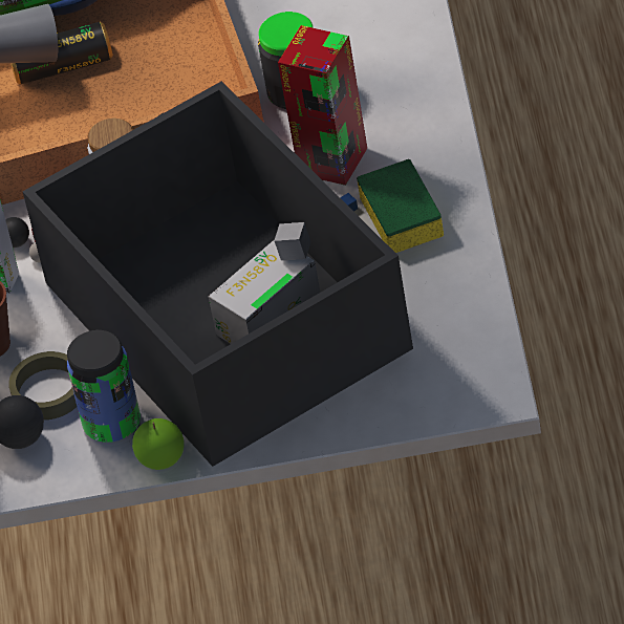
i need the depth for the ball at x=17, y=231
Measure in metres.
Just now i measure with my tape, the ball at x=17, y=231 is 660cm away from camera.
6.6 metres.
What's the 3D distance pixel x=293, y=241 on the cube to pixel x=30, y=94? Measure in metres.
Approximately 0.71 metres.
